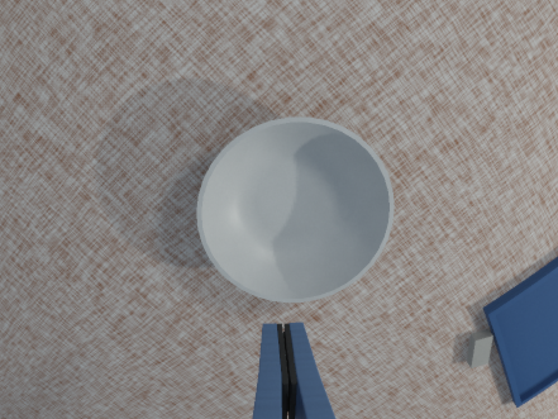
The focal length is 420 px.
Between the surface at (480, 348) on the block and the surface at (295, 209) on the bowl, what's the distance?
214 millimeters.

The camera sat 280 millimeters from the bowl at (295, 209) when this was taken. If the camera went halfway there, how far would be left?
140 millimeters.

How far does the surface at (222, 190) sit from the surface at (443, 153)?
154 millimeters.

